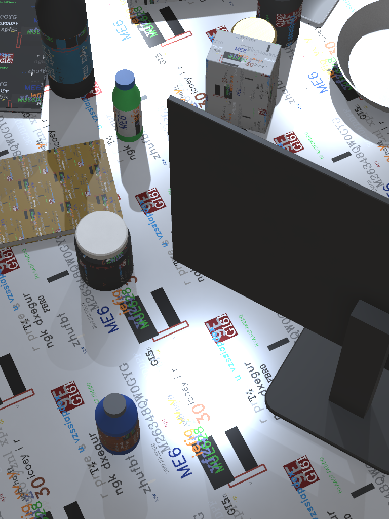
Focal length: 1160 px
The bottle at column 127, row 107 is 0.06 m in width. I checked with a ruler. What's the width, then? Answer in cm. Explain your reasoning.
True size = 6.0 cm (your figure)
No estimate is needed, so the answer is 6.0 cm.
